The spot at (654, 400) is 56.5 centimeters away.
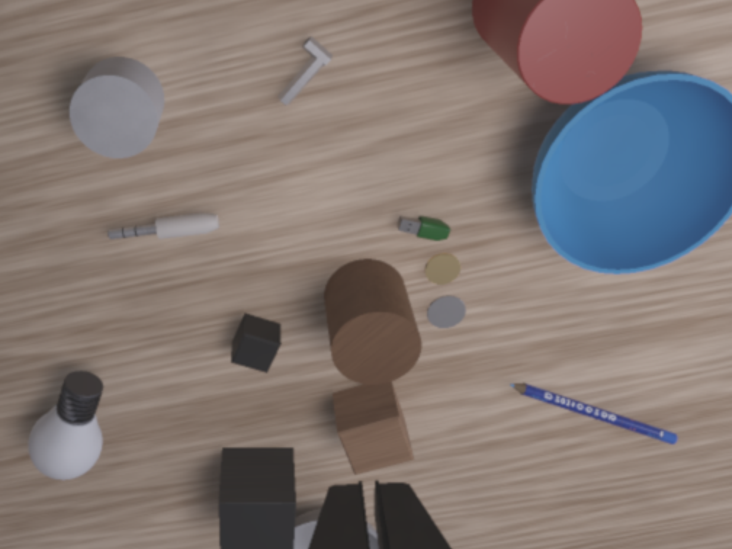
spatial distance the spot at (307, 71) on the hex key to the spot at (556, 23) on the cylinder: 13.4 centimeters
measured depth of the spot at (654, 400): 56.5 centimeters
